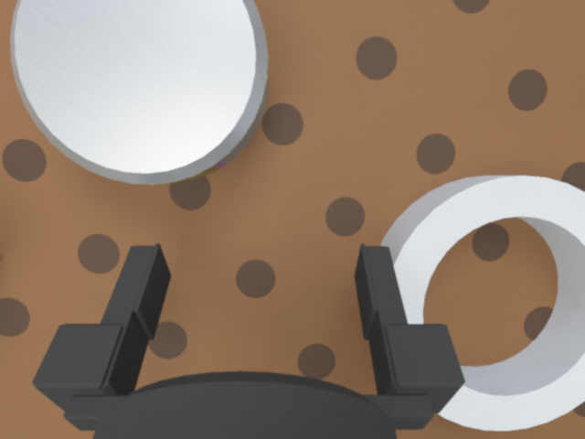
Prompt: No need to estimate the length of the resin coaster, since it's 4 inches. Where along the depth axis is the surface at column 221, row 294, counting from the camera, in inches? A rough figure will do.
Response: 7 inches.

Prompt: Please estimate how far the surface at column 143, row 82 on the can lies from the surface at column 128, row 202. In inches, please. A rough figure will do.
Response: 2 inches.

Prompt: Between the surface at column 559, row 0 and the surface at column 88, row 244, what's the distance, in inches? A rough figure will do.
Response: 9 inches.

